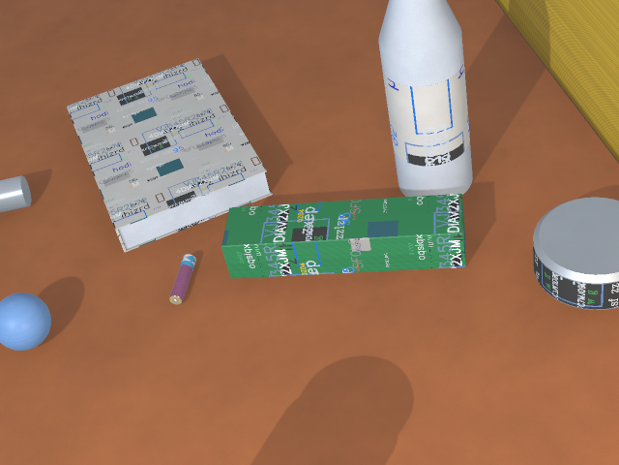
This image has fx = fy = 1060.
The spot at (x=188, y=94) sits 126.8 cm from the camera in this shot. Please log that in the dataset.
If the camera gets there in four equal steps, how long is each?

31.7 cm

